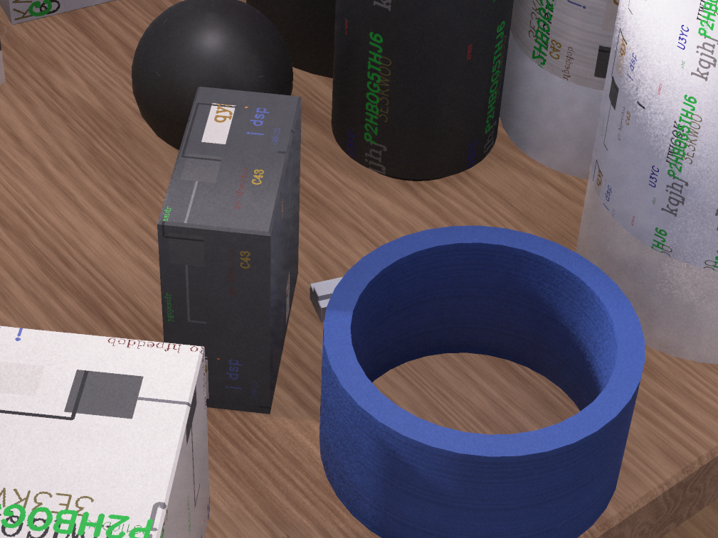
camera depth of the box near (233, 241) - 46.9 cm
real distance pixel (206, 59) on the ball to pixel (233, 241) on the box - 11.6 cm
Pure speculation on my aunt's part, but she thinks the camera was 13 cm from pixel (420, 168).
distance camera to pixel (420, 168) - 58.9 cm
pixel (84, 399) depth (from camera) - 42.6 cm
